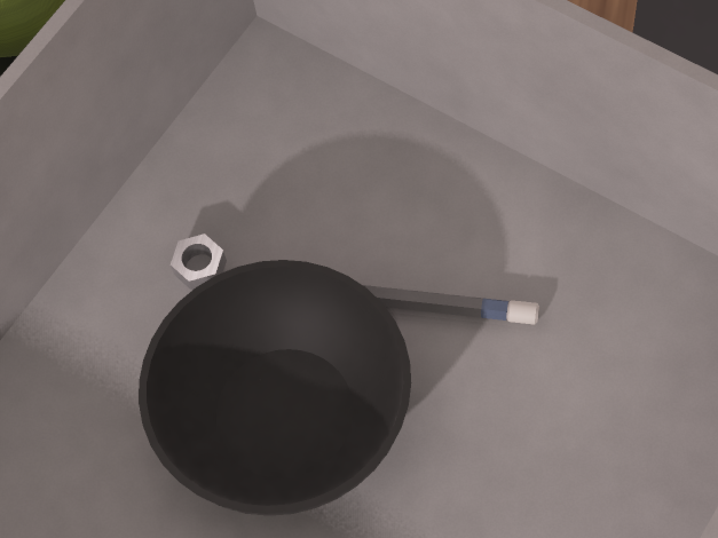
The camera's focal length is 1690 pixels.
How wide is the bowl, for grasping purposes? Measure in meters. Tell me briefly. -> About 0.102 m across.
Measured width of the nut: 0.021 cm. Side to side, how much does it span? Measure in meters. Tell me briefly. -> That 0.021 cm doesn't fit this picture. I'd estimate 0.021 m.
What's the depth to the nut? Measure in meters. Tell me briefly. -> Estimated at 0.698 m.
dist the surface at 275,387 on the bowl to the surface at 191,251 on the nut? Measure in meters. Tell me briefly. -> Roughly 0.071 m in a straight line.
